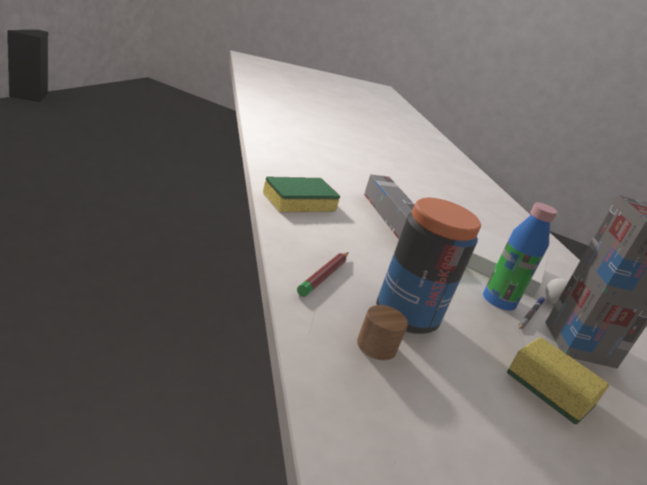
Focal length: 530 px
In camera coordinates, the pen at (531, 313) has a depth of 73.7 centimeters.
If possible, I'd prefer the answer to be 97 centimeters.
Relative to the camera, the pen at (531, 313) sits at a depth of 73.7 centimeters.
